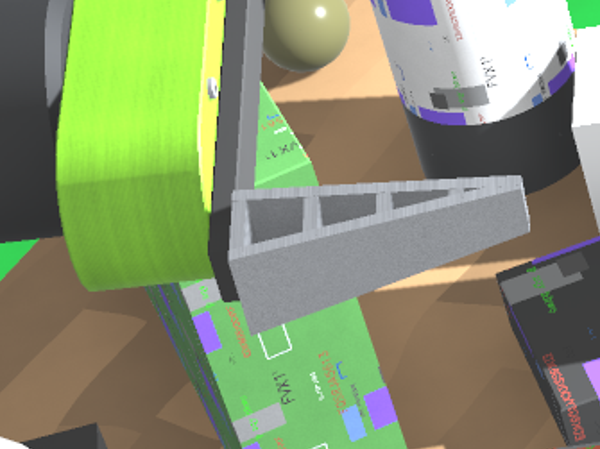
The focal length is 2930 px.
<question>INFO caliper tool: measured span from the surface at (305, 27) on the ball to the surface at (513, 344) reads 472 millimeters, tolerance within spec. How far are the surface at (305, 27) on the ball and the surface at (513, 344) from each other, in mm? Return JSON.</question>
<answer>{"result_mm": 472}</answer>
